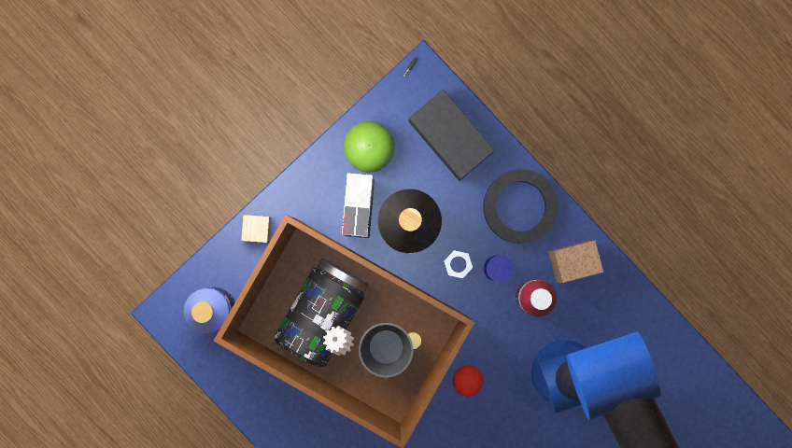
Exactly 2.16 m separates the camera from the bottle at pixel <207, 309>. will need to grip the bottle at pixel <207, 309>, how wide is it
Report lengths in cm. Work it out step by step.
Depth = 216.0 cm, as given
Edge pixels: (188, 298), (225, 318)
Apparent size = √((225 − 188)² + (318 − 298)²) = 42 px
Focal length ≈ 1490 px
Physical size = depth × apparent size / focal length = 216.0 × 42 / 1490 = 6.1 cm
